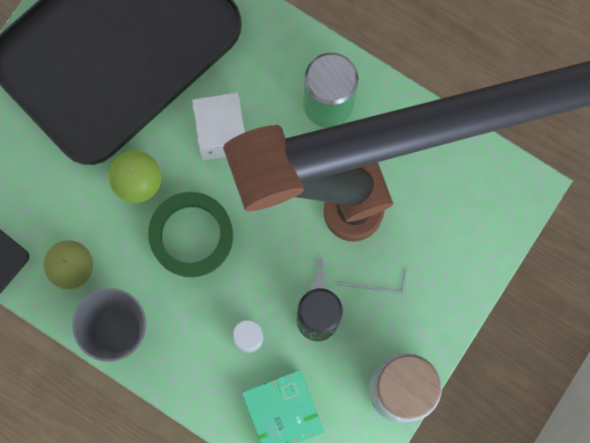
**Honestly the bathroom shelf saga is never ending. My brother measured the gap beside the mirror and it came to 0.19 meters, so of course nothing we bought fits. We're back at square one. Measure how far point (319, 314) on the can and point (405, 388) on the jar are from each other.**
About 0.13 meters apart.

